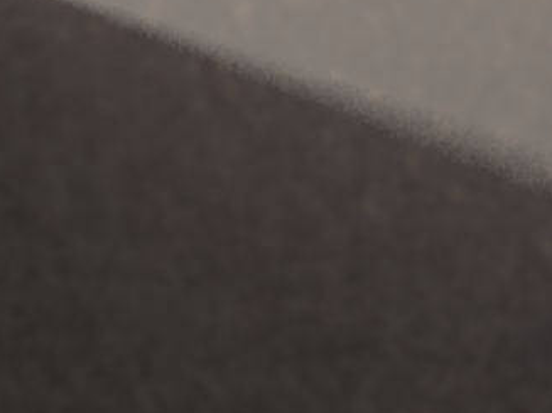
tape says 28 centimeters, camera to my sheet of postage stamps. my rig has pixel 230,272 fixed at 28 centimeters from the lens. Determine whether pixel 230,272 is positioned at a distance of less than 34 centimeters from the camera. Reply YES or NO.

YES

